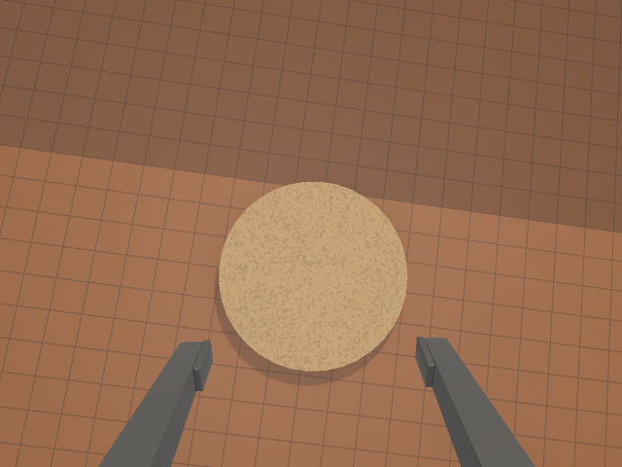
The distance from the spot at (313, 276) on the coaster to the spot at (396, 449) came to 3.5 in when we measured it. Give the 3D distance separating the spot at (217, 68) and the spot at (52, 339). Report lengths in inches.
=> 6 in.
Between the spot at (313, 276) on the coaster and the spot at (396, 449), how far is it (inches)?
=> 3.5 in.
